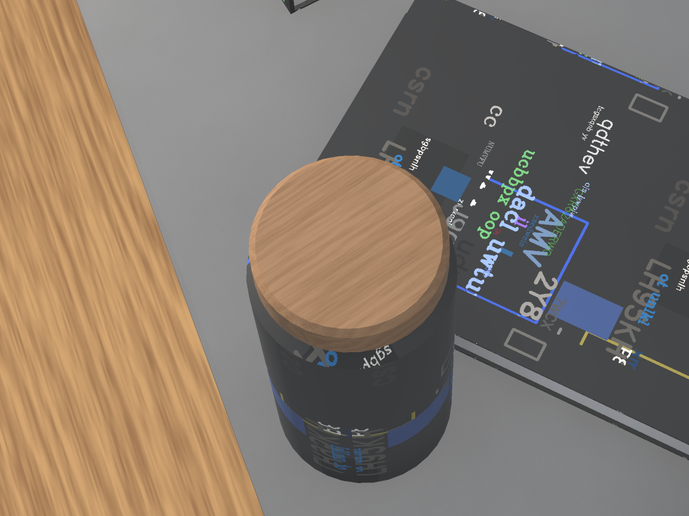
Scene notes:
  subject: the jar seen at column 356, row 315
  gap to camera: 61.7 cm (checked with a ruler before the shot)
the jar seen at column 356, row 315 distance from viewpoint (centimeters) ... 61.7
